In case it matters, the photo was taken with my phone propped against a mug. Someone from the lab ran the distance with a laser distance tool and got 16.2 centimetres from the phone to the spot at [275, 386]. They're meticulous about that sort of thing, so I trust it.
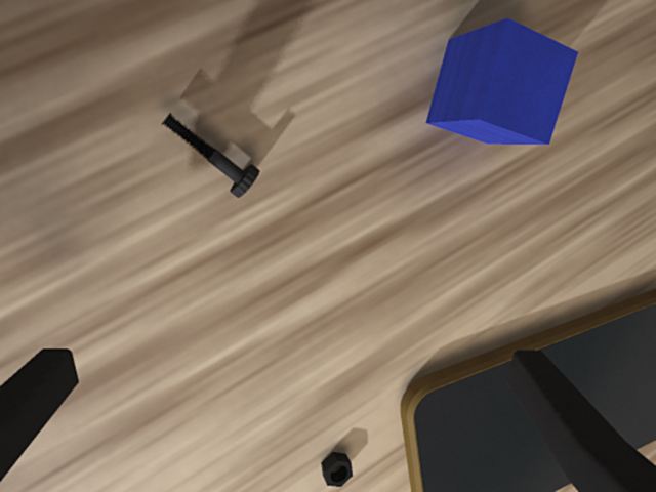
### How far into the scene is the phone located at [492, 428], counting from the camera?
around 19.2 centimetres

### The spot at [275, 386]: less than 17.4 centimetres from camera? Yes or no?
yes

